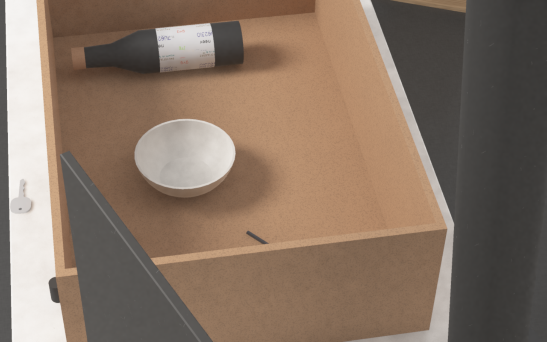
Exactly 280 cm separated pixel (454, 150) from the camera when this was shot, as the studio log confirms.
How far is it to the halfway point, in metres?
1.4 metres
